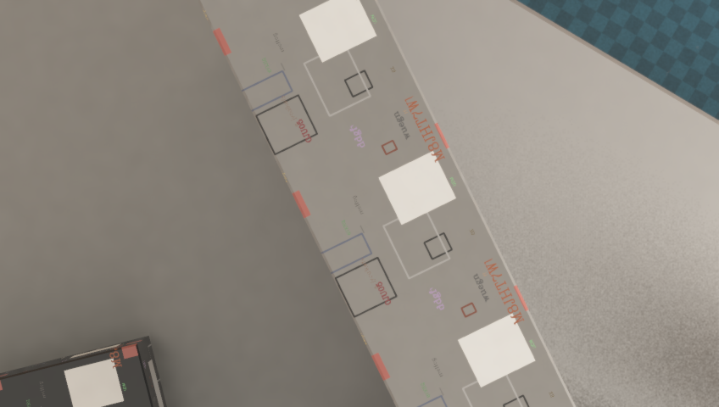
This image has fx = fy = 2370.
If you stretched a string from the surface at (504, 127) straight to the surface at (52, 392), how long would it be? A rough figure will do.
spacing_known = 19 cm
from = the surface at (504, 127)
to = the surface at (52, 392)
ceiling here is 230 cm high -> 19 cm
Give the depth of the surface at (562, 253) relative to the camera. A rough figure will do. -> about 87 cm
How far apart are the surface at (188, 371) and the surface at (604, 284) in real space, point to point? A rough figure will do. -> about 16 cm
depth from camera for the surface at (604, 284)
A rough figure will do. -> about 87 cm
